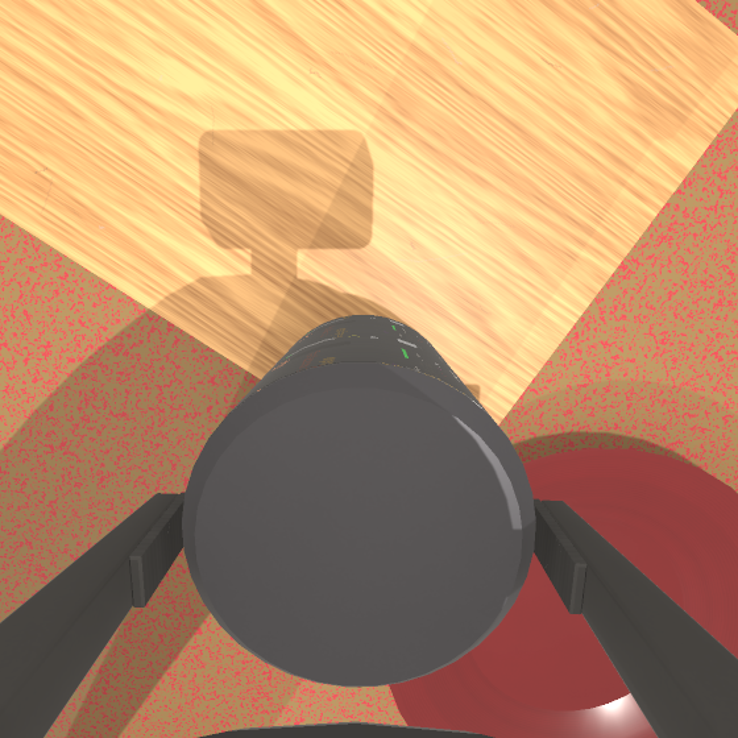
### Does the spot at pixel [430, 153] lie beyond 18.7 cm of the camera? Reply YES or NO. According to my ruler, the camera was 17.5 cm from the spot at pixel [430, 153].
NO

